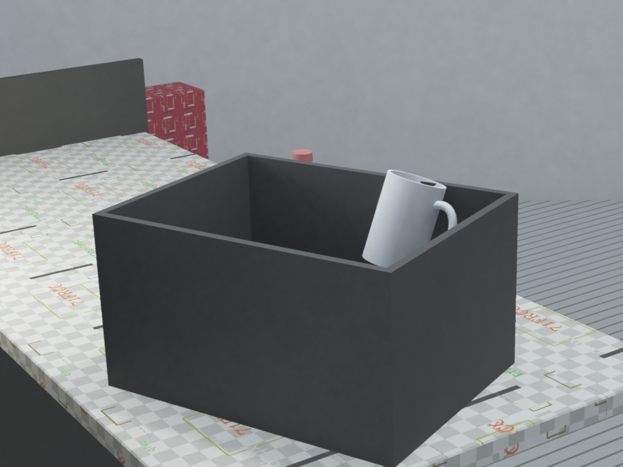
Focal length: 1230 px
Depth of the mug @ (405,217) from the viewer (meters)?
1.45
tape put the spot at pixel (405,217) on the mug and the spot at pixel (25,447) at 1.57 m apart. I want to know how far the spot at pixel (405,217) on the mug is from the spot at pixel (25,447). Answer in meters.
1.57
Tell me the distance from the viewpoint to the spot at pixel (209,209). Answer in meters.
1.6
